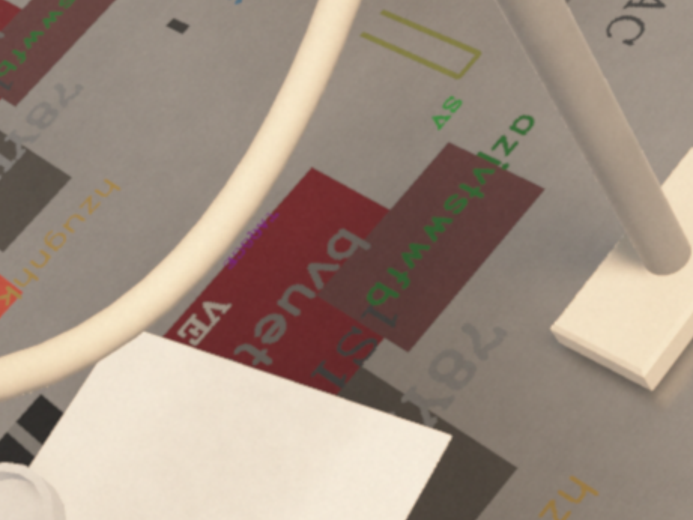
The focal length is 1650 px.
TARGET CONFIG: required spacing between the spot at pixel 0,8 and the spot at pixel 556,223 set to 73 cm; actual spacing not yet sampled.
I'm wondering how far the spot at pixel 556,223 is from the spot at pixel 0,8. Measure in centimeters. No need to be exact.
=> 45
